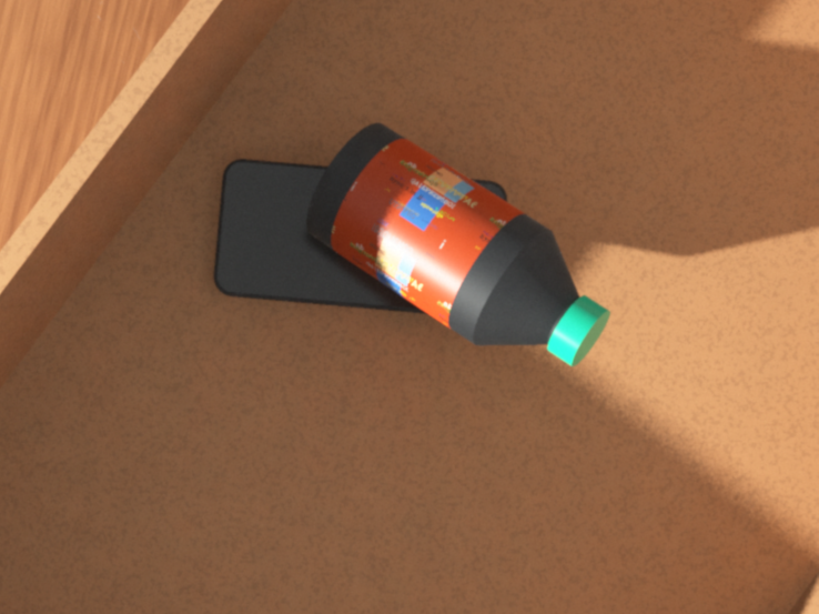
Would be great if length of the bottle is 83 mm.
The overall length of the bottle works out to 144 mm.
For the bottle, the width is 61 mm.
